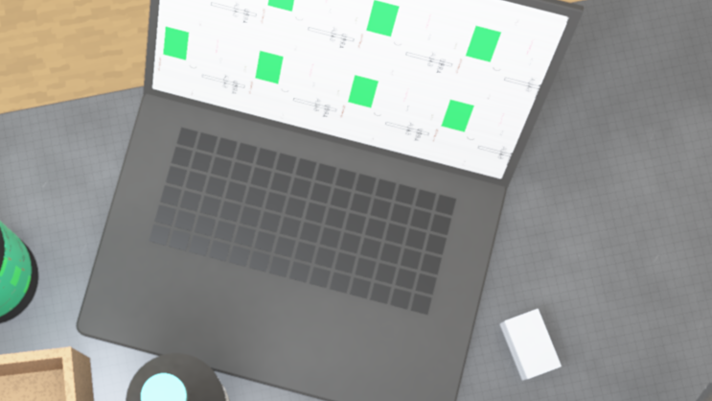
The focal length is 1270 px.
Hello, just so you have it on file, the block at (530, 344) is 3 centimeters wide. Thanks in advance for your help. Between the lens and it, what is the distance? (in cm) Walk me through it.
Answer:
Physical size ≈ 3.0 cm (given)
Endpoints: (511, 352), (548, 337)
Apparent size = √((548 − 511)² + (352 − 337)²) = 40 px
Depth = focal length × physical size ÷ apparent size = 1270 × 3.0 ÷ 40 = 95.2 cm
